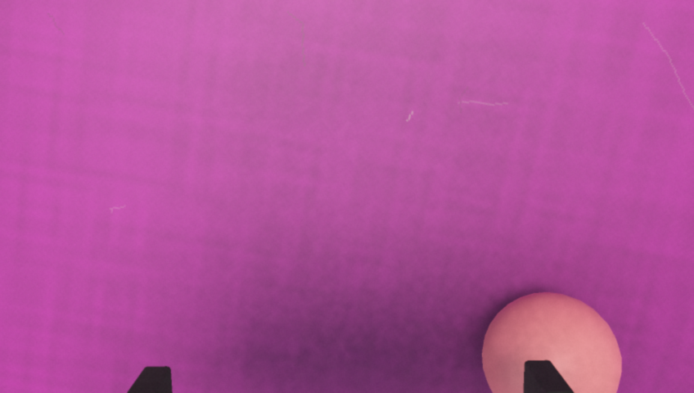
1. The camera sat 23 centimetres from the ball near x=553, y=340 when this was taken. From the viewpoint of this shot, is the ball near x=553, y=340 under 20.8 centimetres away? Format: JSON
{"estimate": false}
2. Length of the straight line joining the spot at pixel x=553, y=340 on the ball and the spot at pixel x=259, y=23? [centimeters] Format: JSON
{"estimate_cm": 16.8}
